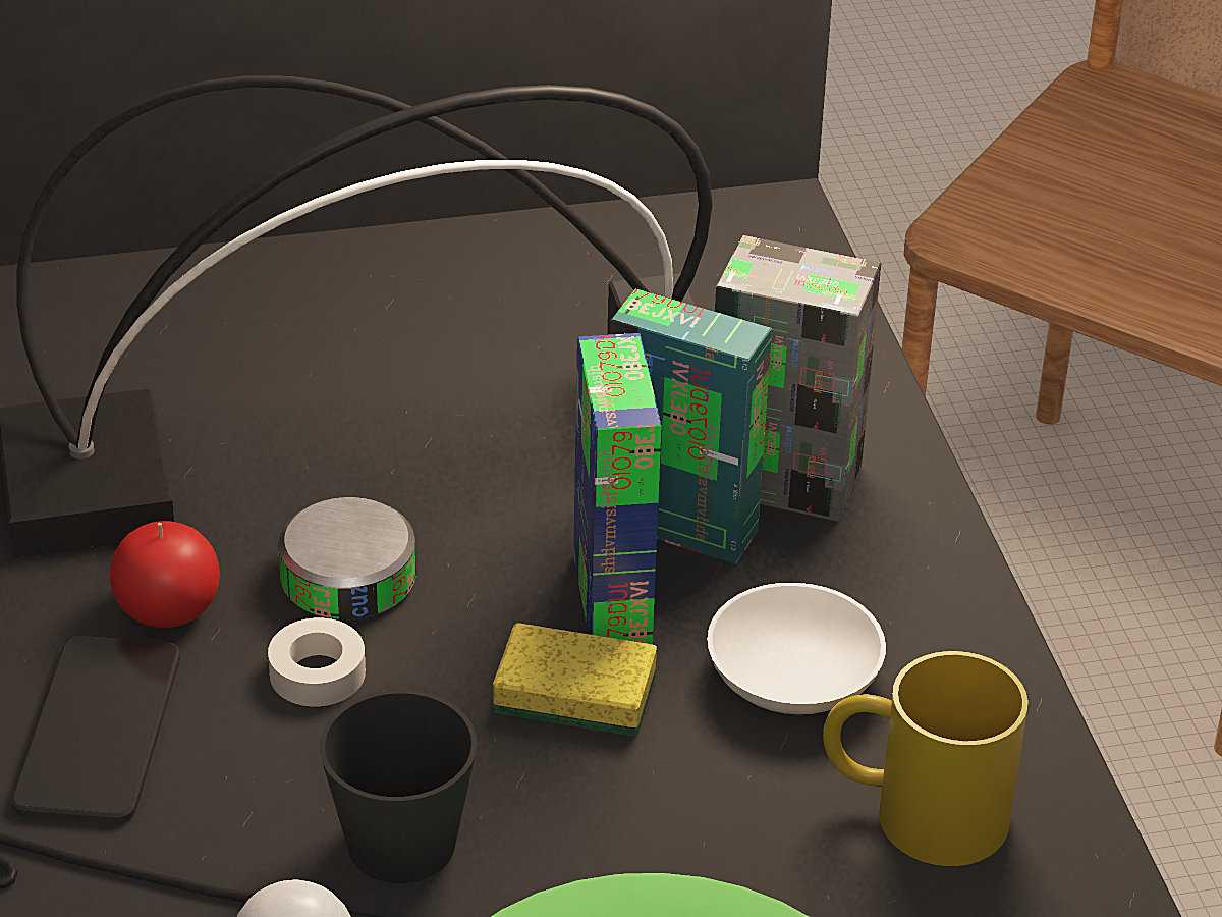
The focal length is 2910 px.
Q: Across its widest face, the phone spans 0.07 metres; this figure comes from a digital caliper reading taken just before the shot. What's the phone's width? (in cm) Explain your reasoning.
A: Real size = 7.0 cm (as stated)
There's nothing to calculate: the width is 7.0 cm.
